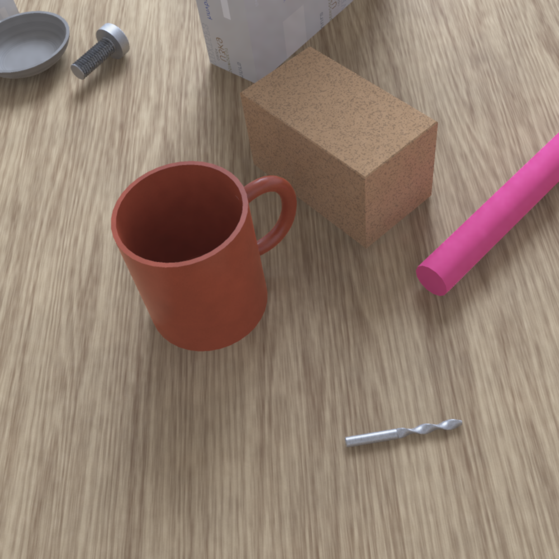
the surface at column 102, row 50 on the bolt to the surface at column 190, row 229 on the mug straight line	0.243 m
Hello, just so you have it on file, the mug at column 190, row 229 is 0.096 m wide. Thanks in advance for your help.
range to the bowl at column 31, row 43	0.691 m
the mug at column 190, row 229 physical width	0.096 m
